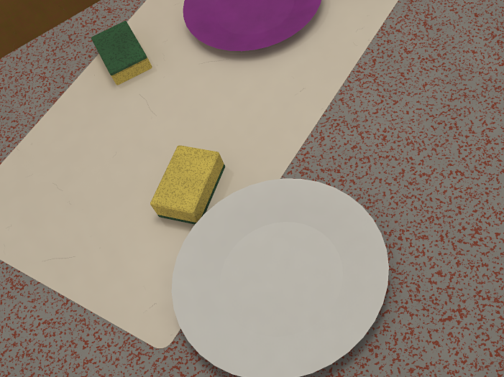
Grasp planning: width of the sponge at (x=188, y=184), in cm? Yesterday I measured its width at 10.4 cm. 10.4 cm
